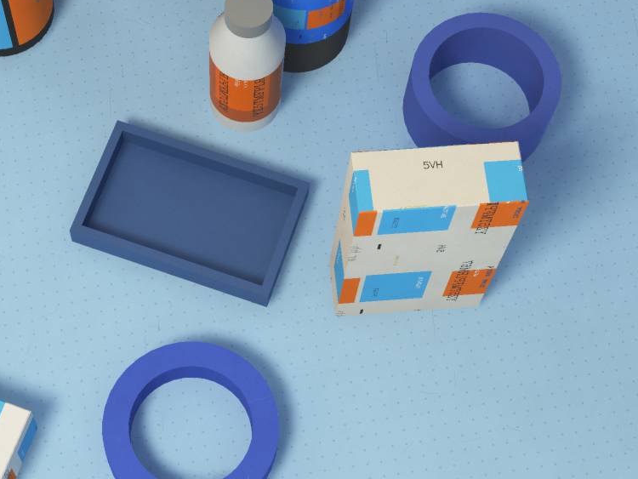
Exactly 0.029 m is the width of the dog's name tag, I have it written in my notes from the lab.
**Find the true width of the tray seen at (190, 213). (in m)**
0.088 m, roughly.

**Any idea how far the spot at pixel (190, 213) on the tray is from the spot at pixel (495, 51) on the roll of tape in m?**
Roughly 0.238 m in a straight line.

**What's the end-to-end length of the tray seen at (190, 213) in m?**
0.138 m end to end.

